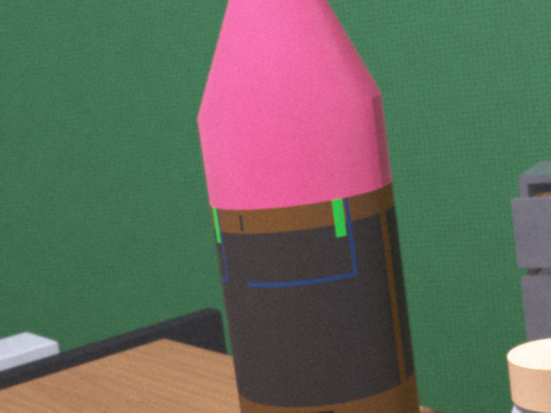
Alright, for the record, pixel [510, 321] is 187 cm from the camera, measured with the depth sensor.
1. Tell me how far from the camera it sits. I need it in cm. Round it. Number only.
187
